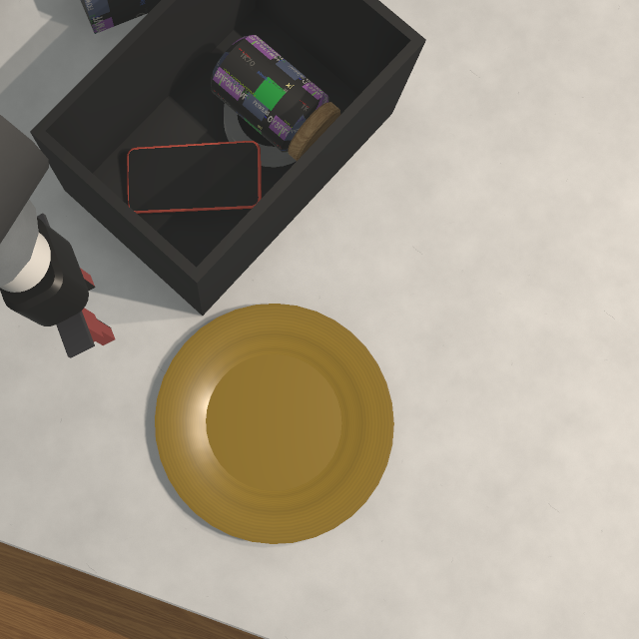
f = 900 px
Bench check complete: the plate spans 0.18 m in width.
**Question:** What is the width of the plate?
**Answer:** 0.18 m

